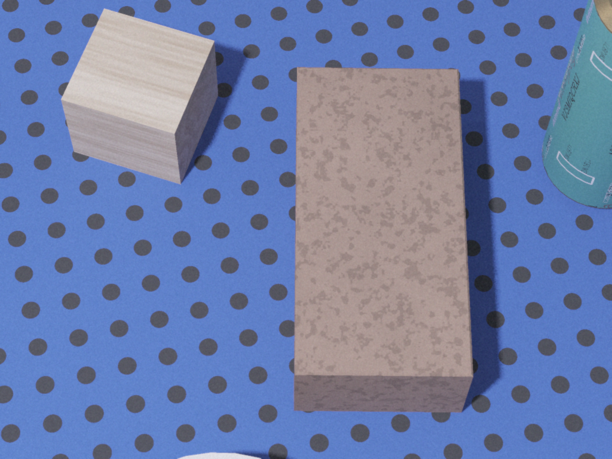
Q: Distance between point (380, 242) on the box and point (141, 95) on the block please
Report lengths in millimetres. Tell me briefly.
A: Looks like 122 millimeters.
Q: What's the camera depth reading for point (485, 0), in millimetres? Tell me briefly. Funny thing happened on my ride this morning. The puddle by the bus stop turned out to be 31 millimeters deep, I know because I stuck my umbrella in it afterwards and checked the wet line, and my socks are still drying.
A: Approximately 730 millimeters.
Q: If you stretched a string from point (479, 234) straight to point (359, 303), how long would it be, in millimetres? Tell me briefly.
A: Around 90 millimeters, point to point.
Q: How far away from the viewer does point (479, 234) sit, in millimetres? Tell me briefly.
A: About 674 millimeters.
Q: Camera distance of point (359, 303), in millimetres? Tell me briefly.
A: Roughly 610 millimeters from the viewpoint.
